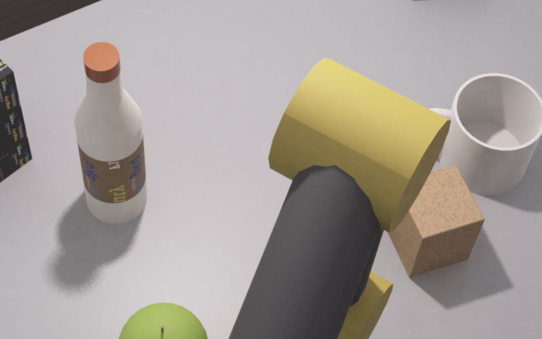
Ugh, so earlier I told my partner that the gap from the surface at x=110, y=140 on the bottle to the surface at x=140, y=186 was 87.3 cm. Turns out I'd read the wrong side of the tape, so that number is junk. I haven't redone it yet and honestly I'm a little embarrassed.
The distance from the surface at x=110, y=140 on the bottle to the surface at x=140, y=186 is 10.1 cm.
